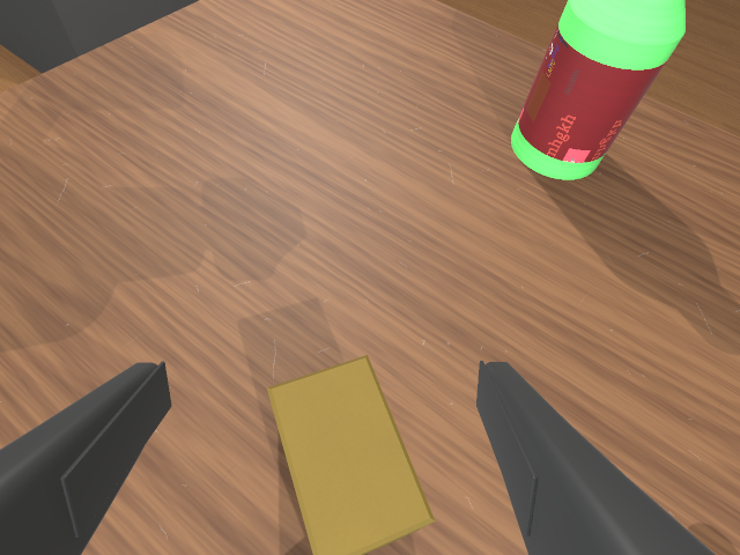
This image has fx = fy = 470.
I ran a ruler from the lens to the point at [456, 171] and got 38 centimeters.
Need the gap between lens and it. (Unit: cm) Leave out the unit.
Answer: 38
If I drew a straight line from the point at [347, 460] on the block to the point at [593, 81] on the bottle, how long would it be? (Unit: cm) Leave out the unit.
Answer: 28.9
